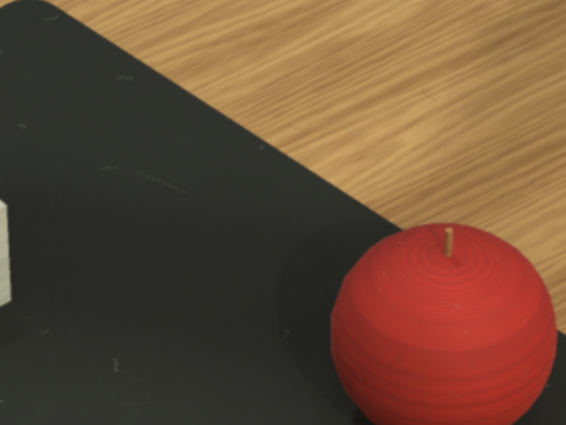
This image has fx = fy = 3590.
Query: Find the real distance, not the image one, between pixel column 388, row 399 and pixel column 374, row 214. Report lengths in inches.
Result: 5.4 inches
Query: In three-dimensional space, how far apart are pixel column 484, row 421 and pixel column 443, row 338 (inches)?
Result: 1.3 inches
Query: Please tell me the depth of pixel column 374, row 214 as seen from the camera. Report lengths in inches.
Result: 50.2 inches
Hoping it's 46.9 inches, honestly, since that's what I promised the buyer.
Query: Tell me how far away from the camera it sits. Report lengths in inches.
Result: 50.2 inches
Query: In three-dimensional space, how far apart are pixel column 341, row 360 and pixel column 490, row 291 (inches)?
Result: 2.2 inches
